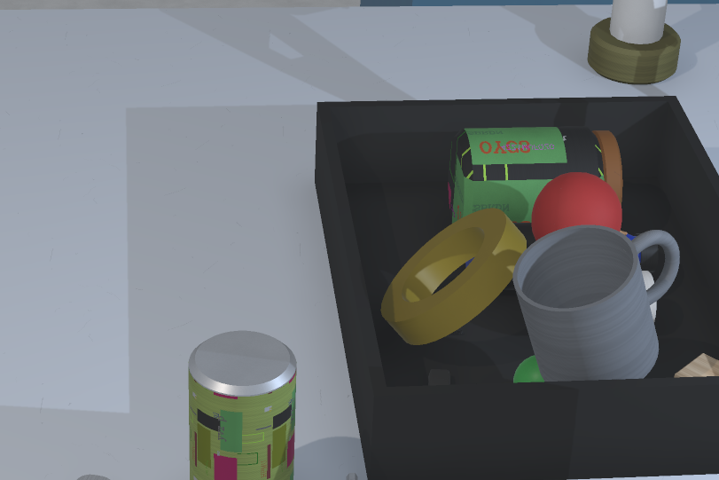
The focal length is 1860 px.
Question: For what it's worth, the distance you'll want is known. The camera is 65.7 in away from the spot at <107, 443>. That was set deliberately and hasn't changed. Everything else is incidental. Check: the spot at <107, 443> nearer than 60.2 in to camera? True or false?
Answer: false

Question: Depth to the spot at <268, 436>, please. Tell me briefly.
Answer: The depth is 59.3 in.

